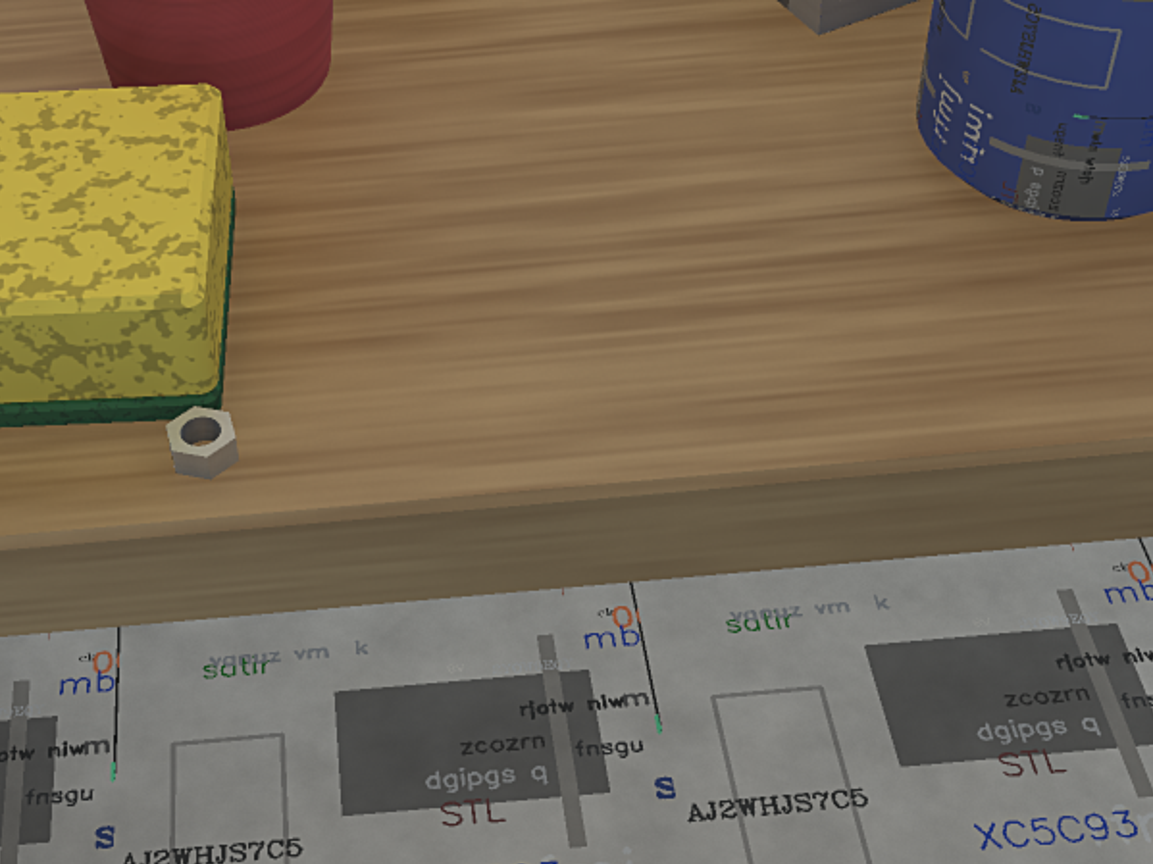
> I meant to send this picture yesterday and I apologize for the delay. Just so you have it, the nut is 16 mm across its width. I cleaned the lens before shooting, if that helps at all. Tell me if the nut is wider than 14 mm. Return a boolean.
true
